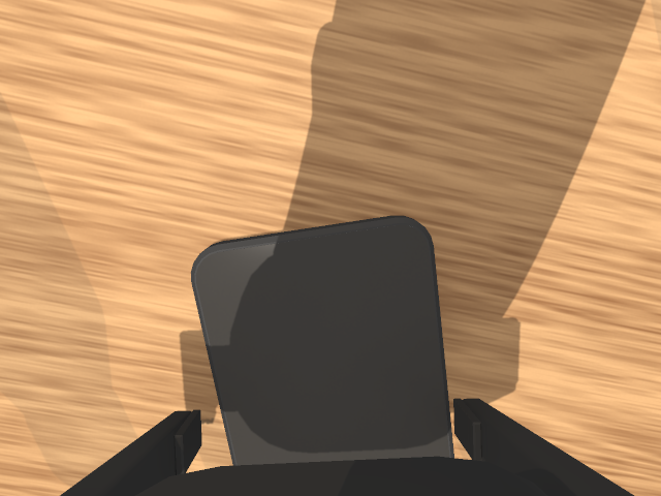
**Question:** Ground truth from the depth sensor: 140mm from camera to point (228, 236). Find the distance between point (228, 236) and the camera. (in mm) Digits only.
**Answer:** 140

